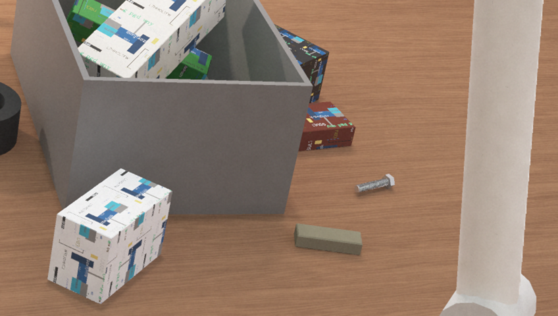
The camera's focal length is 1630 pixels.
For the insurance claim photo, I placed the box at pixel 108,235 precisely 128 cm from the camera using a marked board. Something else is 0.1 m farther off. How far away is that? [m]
1.38 m

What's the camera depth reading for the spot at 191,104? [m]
roughly 1.39 m

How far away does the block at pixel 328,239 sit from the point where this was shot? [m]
roughly 1.44 m

